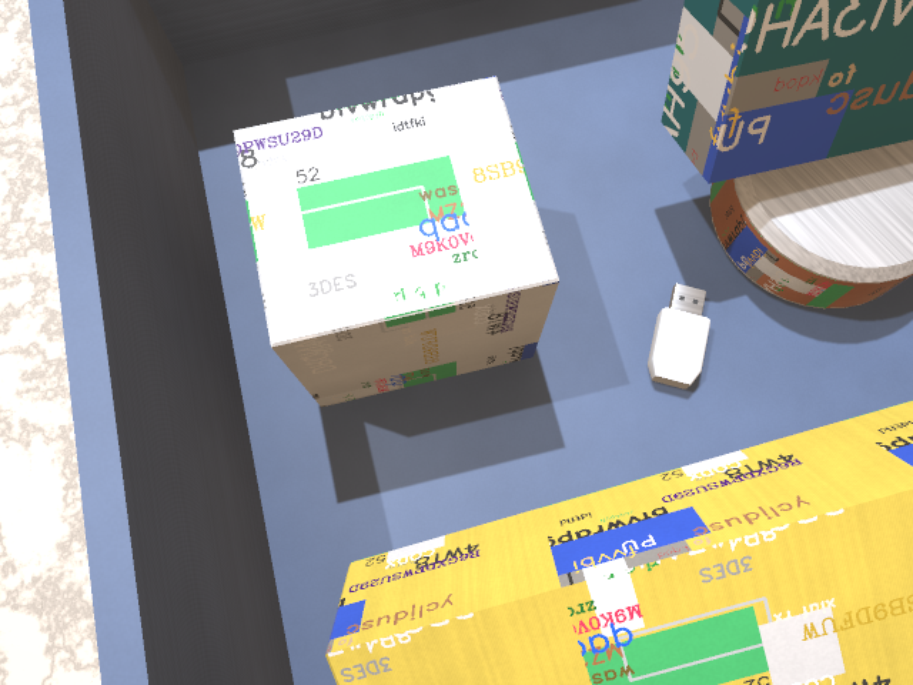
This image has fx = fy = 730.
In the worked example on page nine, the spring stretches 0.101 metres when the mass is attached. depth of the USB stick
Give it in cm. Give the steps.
Actual size: about 2.0 cm
Endpoints: (655, 331), (707, 341)
Size in pixels = sqrt((707 - 655)^2 + (341 - 331)^2) = 53 px
Distance = focal length * actual size / size in pixels = 730 * 2.0 / 53 = 27.5 cm
